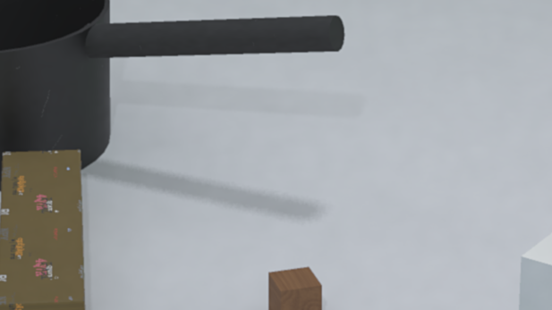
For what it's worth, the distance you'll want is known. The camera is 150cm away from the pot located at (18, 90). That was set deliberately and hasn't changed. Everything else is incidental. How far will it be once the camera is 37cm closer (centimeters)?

113cm.

